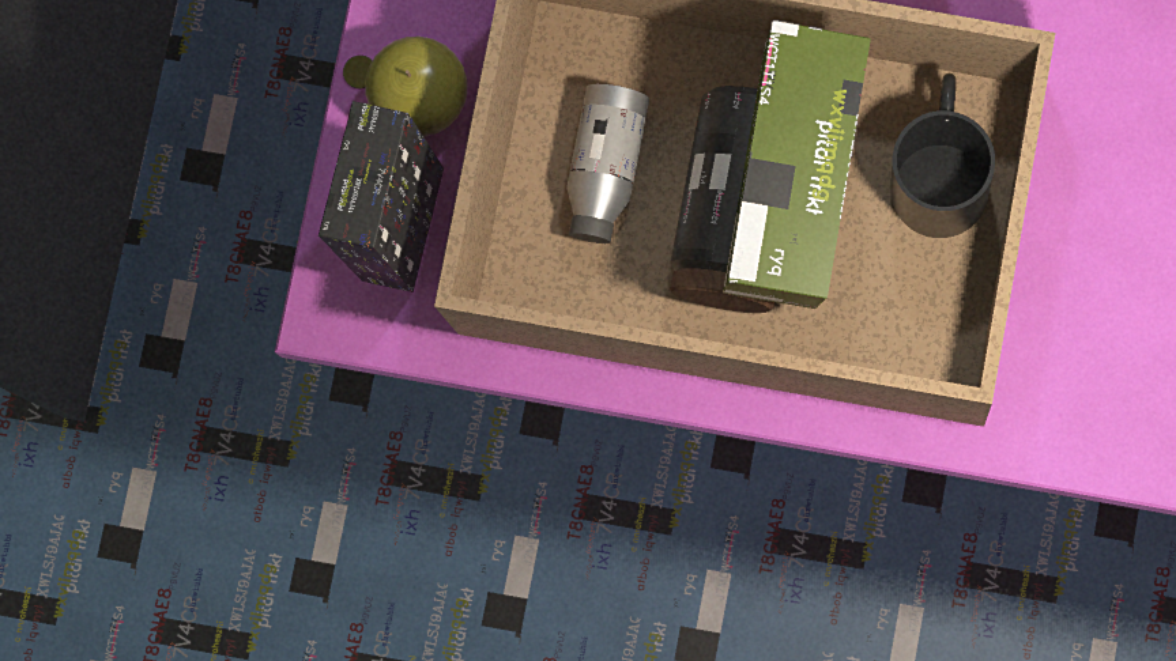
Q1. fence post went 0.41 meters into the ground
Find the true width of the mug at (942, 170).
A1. 0.07 meters

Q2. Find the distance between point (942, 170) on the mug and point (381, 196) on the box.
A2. 0.41 meters

